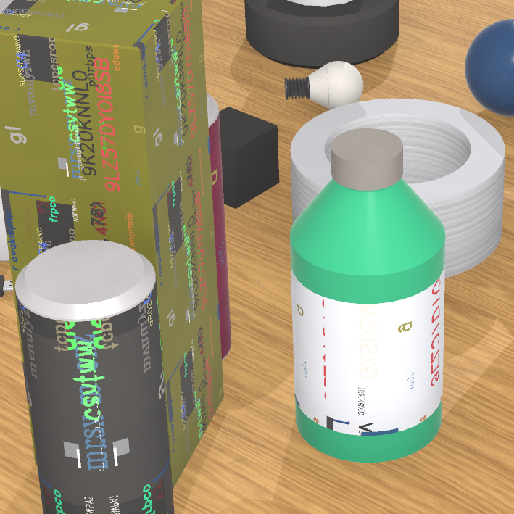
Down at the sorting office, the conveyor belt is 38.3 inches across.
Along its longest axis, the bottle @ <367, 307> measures 5.8 inches.
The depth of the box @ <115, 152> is 28.1 inches.
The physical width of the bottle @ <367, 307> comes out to 2.6 inches.
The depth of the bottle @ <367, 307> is 30.2 inches.
